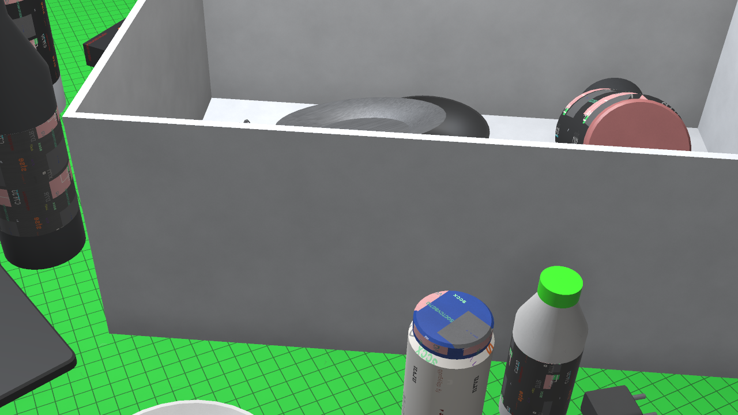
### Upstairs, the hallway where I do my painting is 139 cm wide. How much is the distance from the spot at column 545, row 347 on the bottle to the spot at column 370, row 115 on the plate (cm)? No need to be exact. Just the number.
38

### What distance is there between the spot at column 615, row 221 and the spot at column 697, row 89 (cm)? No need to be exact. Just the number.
44

